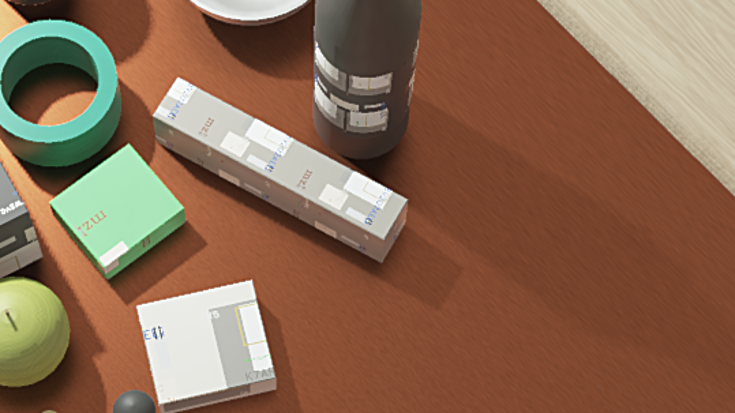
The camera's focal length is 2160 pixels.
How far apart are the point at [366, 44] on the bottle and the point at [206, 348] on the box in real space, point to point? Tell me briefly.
It comes to 26 cm.
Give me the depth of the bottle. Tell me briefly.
It's about 152 cm away.
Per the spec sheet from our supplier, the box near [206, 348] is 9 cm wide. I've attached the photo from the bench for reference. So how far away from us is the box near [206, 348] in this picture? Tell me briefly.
Depth: 164 cm.
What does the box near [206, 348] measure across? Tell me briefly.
9 cm wide.
